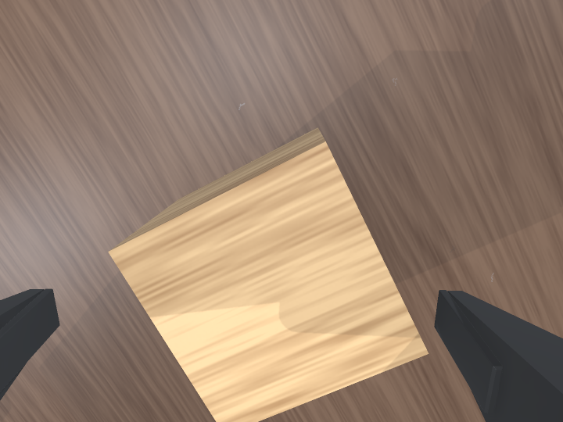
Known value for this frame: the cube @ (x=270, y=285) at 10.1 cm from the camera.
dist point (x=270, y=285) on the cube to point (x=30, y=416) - 15.8 cm
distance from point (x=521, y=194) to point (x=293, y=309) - 10.1 cm
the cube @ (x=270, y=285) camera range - 10.1 cm
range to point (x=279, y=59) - 14.3 cm
